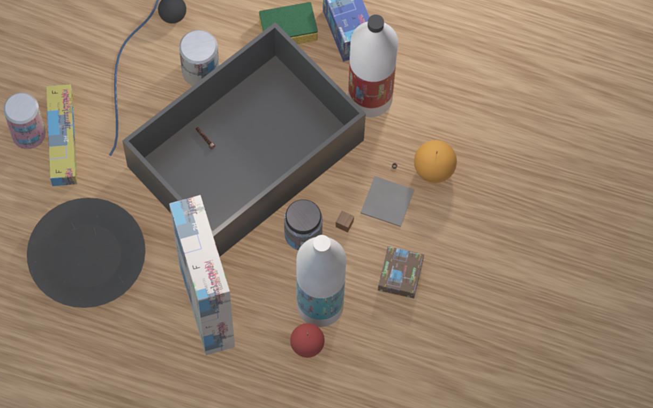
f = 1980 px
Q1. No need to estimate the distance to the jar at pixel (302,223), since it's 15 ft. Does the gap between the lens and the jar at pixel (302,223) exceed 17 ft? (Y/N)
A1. N

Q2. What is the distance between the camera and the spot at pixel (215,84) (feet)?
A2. about 16 ft

